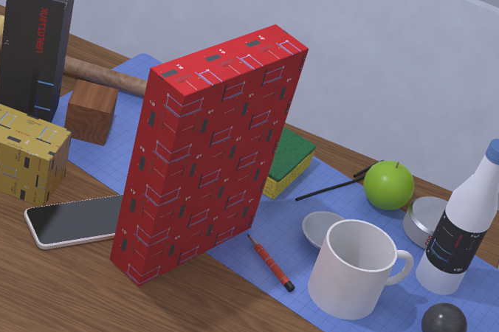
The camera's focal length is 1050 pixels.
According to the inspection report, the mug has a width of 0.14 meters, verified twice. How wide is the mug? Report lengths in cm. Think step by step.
Actual size = 14.0 cm (given)
No estimate is needed, so the answer is 14.0 cm.
